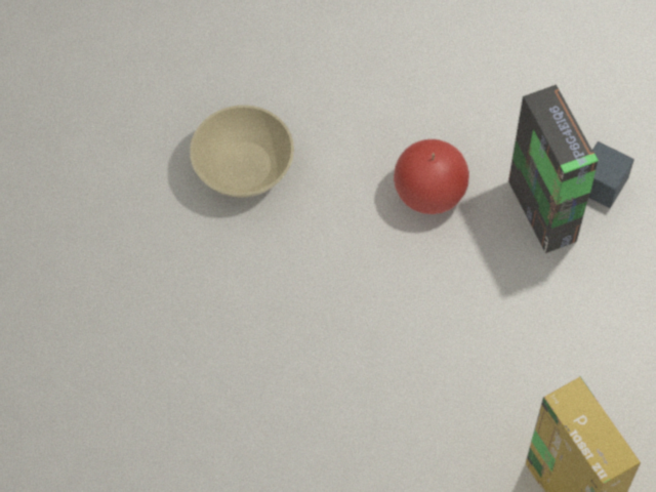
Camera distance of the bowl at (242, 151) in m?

~1.83 m

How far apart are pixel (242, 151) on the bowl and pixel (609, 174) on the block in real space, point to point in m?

~0.39 m

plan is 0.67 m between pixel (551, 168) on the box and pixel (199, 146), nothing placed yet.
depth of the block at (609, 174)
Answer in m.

~1.77 m

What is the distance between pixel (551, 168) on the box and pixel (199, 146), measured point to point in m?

~0.39 m

